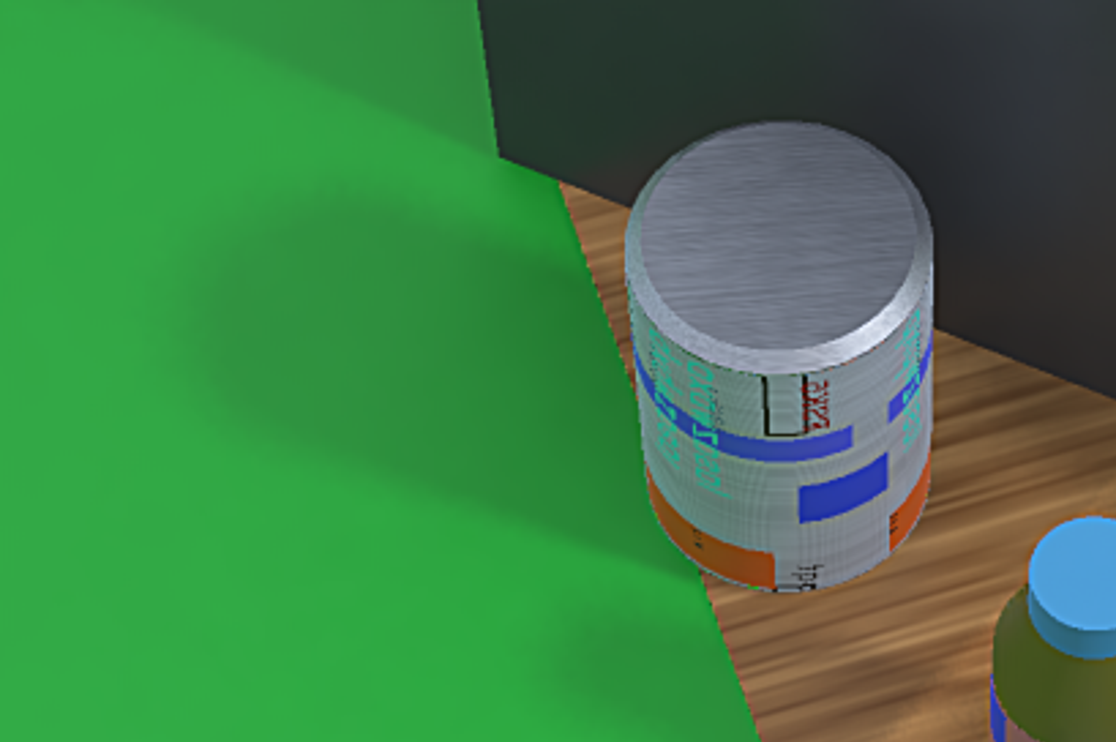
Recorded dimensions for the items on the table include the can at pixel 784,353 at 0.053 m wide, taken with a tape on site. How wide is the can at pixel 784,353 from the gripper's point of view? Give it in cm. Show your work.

Actual size ≈ 5.3 cm (your figure)
Answer: 5.3 cm
